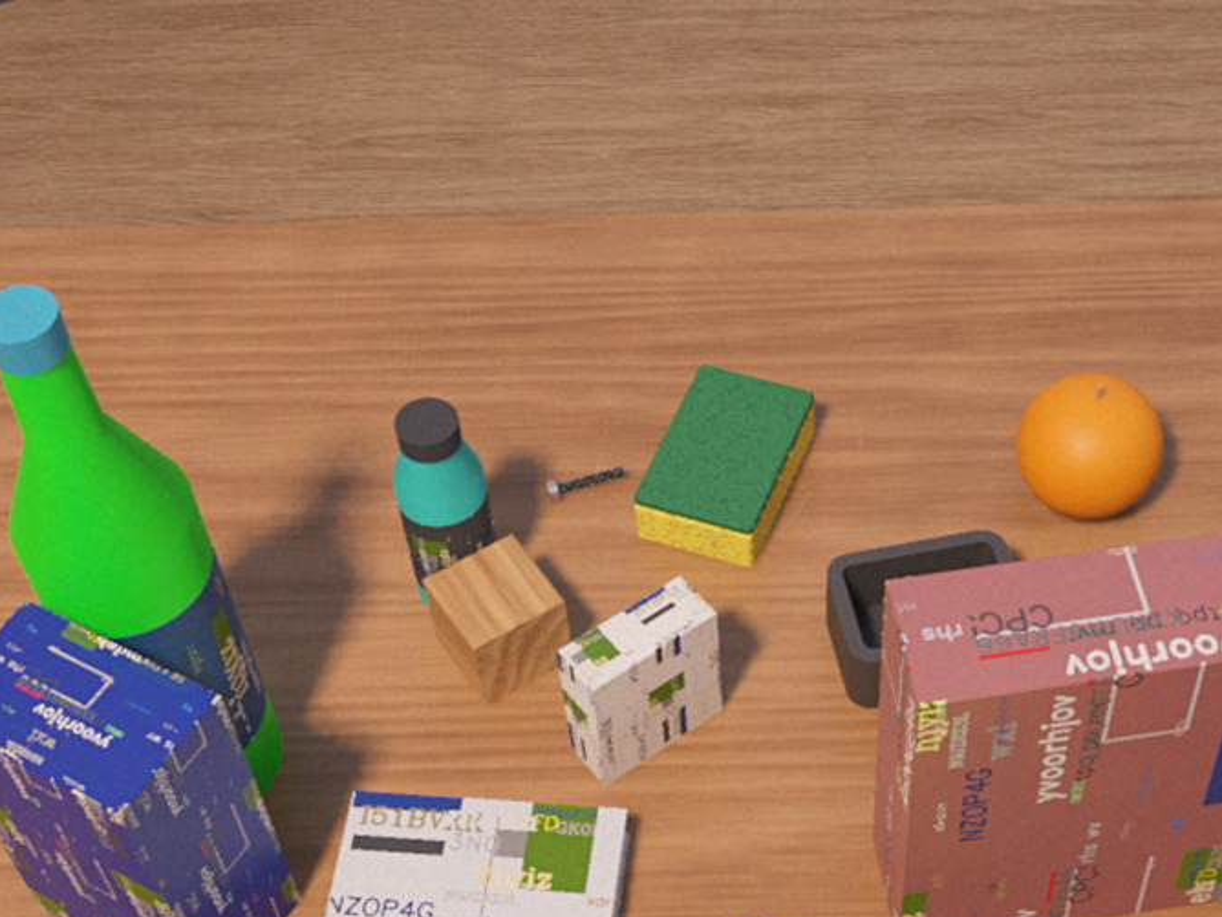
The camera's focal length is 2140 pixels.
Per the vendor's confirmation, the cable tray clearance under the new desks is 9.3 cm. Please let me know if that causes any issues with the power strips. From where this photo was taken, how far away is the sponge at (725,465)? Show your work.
Actual size ≈ 7.0 cm
Edges: (665, 436), (785, 492)
Apparent size = √((785 − 665)² + (492 − 436)²) = 132 px
Depth = focal length × actual size / apparent size = 2140 × 7.0 / 132 = 113.5 cm
